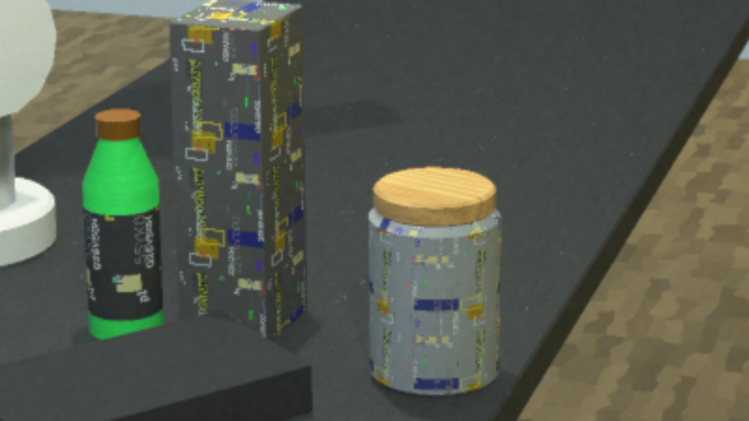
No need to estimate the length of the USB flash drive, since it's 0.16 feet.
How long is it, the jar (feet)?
about 0.5 feet
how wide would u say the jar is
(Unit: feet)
about 0.3 feet
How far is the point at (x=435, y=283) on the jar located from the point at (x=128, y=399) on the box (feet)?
about 0.7 feet
